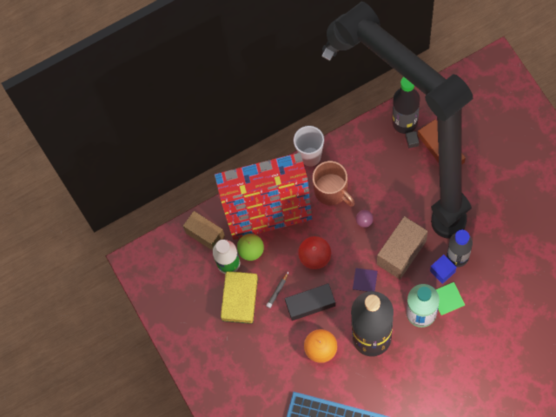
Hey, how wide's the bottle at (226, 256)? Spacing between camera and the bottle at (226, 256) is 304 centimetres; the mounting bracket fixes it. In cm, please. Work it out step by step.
Distance ≈ 304.0 cm (your figure)
Edge pixels: (215, 260), (237, 252)
Span in pixels = √((237 - 215)² + (260 - 252)²) = 23 px
Focal length ≈ 1360 px
Physical span = distance × span in pixels / focal length = 304.0 × 23 / 1360 = 5.1 cm
